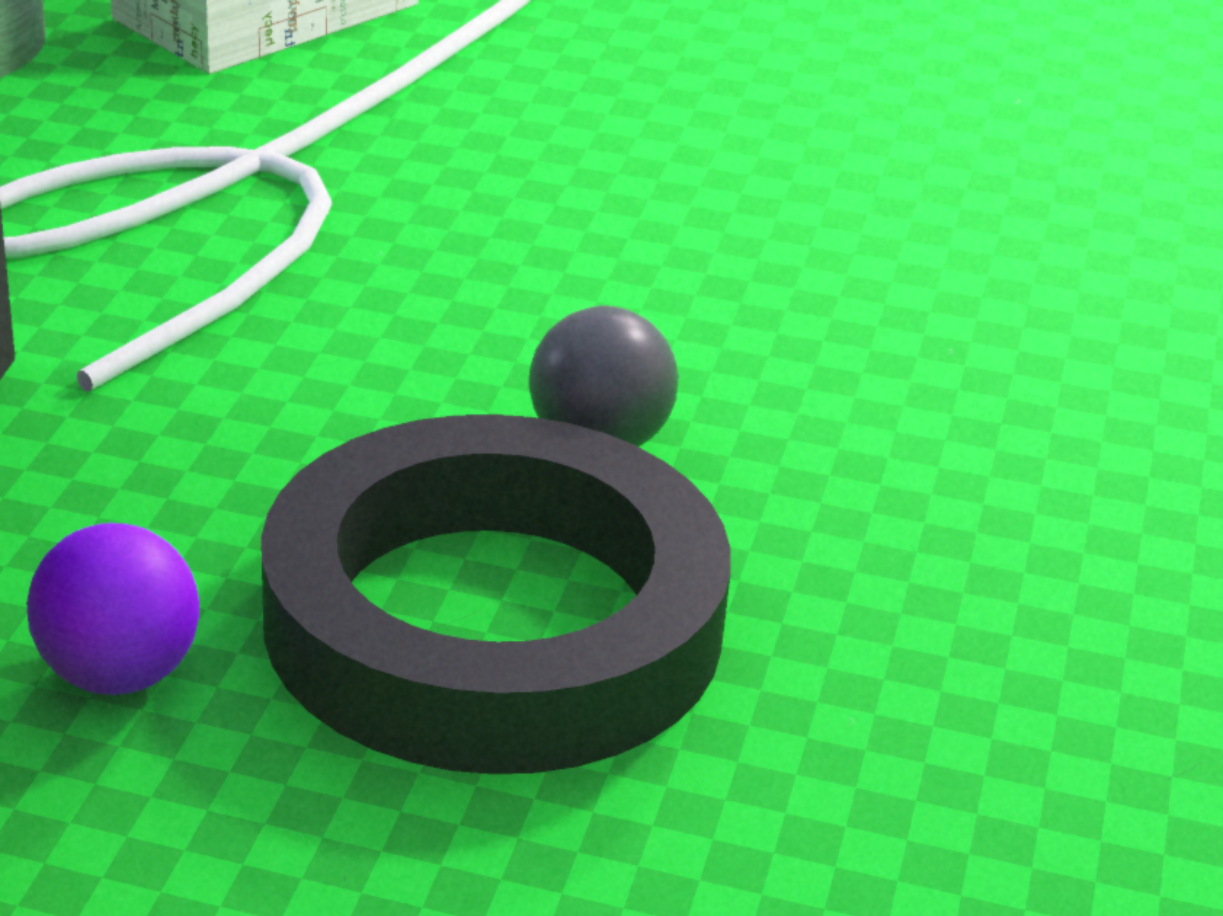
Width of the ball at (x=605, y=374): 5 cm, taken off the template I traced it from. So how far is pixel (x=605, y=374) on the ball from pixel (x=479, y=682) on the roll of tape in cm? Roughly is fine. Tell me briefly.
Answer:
It comes to 16 cm.
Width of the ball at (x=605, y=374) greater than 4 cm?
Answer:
Yes
